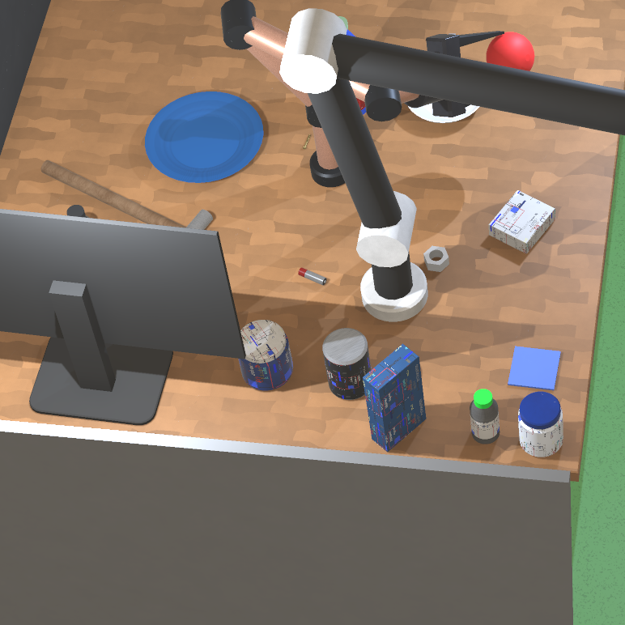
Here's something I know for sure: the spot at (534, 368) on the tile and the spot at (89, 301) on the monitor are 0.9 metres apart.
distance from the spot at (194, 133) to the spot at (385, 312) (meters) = 0.7
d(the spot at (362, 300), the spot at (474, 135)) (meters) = 0.5
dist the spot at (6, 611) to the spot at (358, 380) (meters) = 0.9
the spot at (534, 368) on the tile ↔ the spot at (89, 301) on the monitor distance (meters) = 0.9
